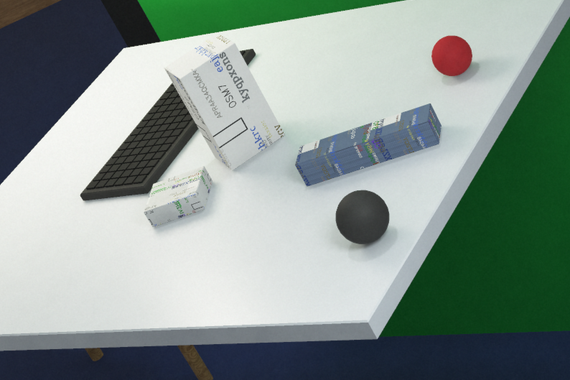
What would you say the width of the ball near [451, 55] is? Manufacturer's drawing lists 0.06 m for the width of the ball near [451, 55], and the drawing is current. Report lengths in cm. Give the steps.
Real size = 6.0 cm (your figure)
So the width is 6.0 cm.
